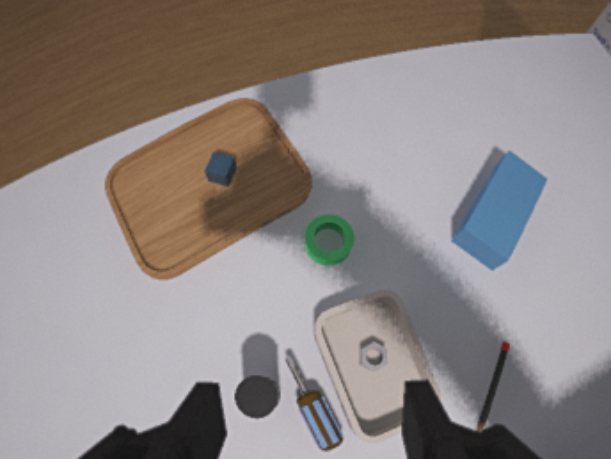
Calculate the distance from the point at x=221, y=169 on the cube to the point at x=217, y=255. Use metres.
0.09 m

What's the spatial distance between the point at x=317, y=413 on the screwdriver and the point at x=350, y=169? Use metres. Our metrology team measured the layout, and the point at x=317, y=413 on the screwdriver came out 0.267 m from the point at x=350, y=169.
0.267 m

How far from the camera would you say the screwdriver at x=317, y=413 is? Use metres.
0.362 m

